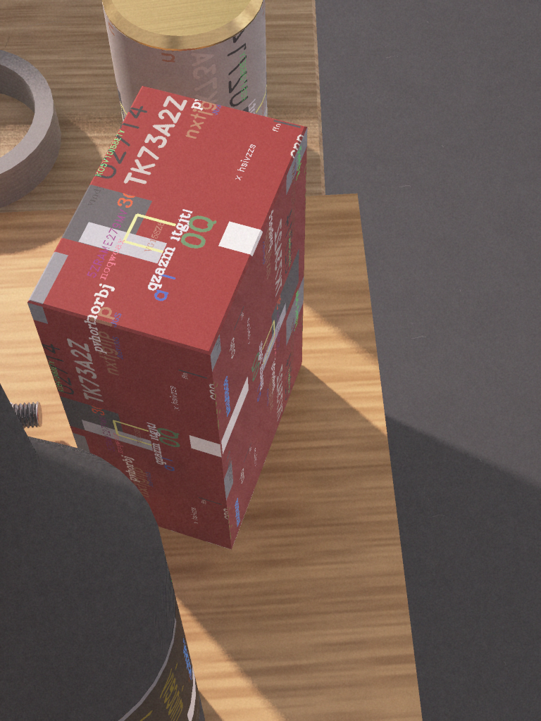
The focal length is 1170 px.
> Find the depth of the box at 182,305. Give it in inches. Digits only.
14.7
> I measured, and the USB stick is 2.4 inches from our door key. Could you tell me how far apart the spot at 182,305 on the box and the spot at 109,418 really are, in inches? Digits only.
3
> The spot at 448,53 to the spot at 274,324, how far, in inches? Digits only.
58.7
